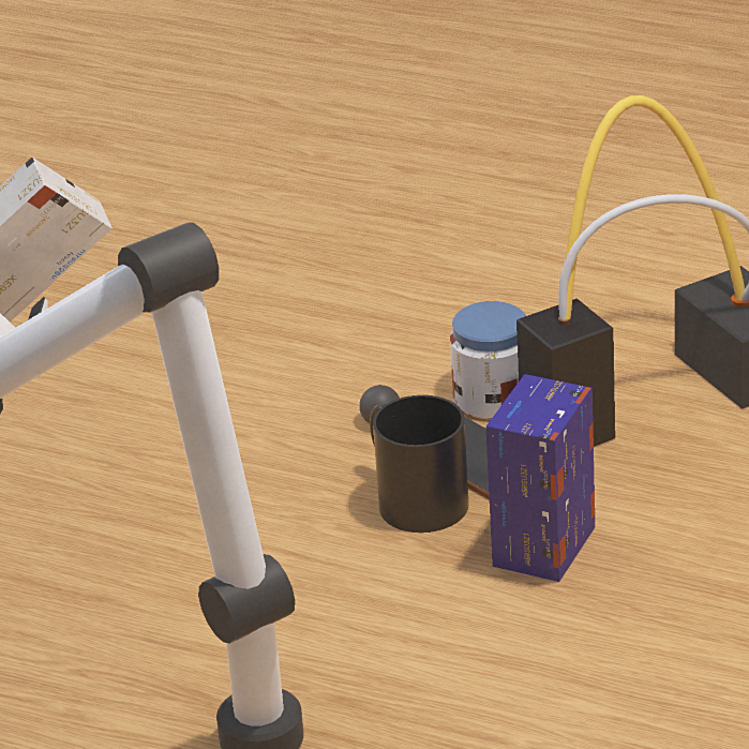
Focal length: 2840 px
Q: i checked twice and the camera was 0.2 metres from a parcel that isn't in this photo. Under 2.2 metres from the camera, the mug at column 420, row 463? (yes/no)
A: No.
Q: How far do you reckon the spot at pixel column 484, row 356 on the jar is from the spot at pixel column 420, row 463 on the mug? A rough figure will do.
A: 0.2 metres.
